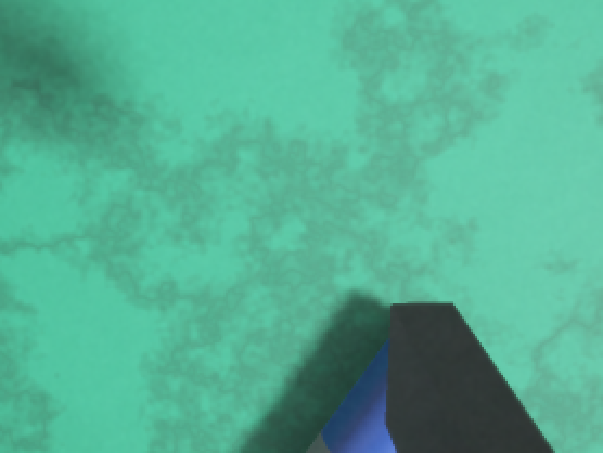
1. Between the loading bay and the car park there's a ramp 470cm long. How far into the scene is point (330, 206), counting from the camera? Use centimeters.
19.1cm.
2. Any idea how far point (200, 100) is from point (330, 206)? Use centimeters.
3.6cm.
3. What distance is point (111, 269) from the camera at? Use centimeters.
19.1cm.
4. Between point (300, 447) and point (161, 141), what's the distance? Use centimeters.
7.7cm.
